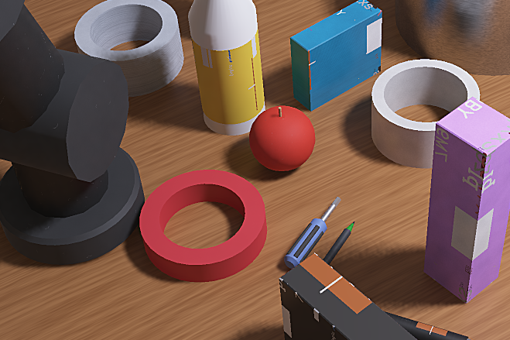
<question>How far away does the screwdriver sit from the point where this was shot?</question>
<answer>0.86m</answer>
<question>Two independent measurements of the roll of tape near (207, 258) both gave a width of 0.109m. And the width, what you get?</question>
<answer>0.109m</answer>
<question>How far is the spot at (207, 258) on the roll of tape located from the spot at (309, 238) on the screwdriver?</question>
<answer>0.09m</answer>
